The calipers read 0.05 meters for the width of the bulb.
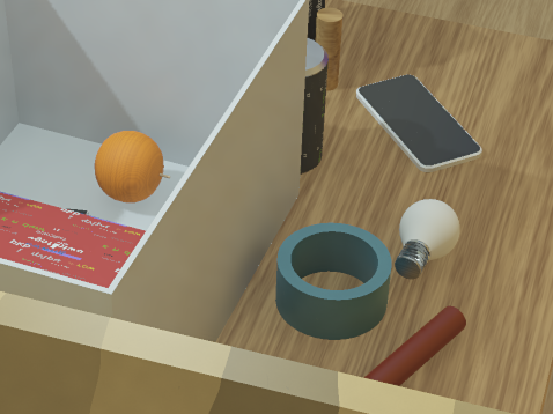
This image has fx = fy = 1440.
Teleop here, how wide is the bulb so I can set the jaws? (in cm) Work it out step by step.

Physical size ≈ 5.0 cm (your figure)
So the width is 5.0 cm.
